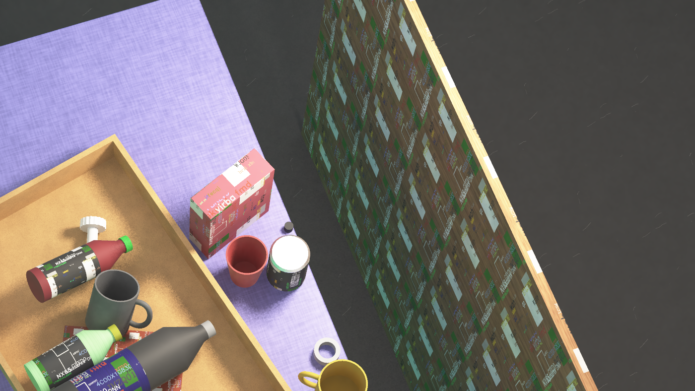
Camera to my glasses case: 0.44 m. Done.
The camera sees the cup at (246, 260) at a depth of 2.88 m.
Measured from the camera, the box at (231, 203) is 2.72 m away.
